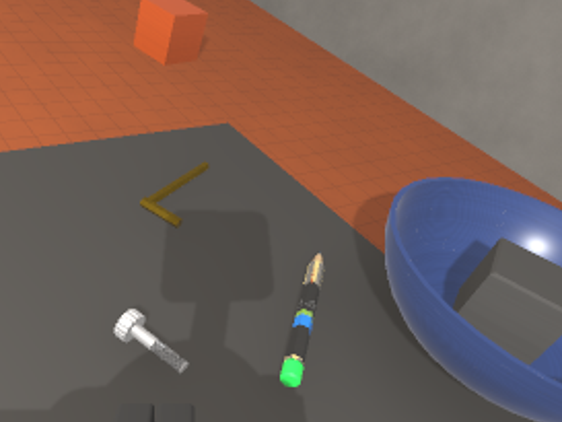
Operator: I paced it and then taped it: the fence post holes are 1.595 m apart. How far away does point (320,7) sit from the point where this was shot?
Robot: 0.784 m
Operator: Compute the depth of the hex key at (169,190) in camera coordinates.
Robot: 0.324 m
